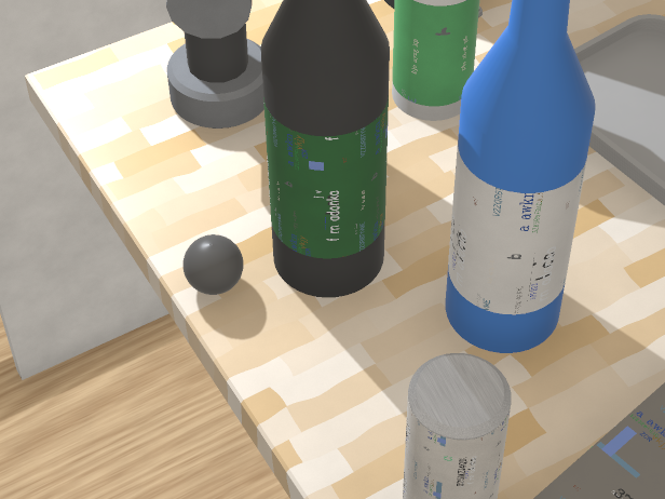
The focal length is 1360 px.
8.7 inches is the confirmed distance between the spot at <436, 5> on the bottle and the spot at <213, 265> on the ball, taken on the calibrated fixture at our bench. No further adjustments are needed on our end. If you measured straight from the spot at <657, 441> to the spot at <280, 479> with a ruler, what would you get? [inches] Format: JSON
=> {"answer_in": 8.3}
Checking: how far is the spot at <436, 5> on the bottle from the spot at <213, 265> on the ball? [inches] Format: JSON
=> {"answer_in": 8.7}
